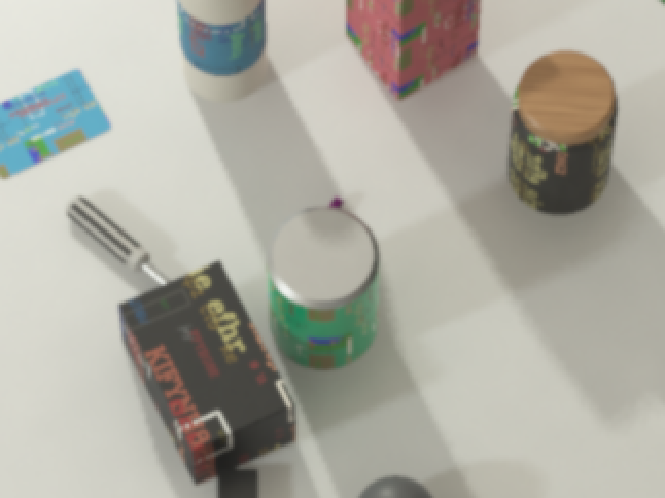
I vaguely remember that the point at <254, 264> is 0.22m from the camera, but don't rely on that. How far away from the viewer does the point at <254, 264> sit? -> 2.75m
